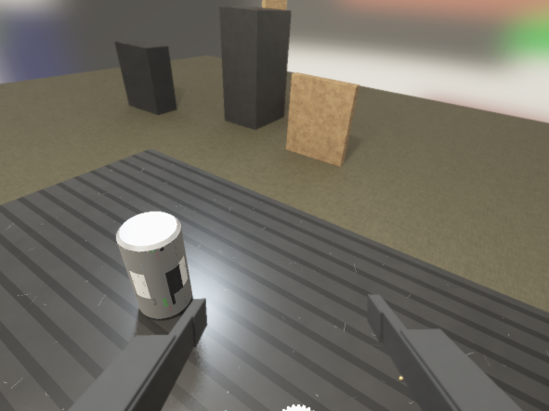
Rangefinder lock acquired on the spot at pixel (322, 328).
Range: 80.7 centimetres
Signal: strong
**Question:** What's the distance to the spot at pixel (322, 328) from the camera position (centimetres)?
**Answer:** 80.7 centimetres

